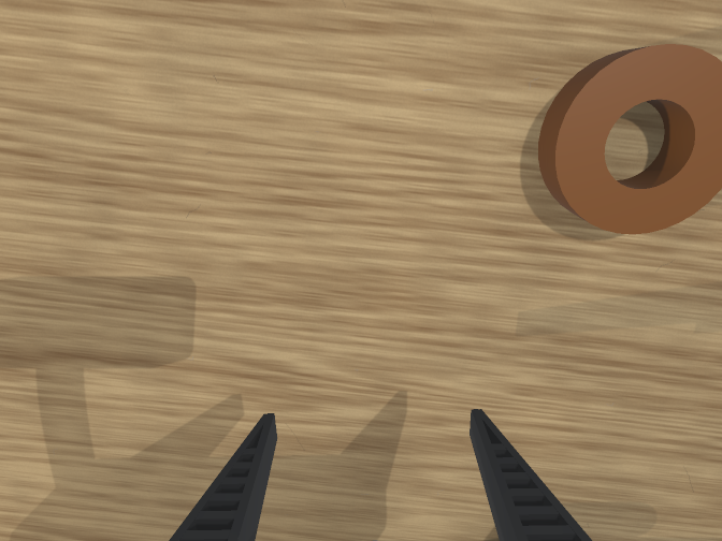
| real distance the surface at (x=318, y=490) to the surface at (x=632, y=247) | 20cm |
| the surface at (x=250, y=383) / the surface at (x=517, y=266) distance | 14cm |
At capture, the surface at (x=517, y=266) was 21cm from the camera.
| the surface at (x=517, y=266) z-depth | 21cm |
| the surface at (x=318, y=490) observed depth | 26cm |
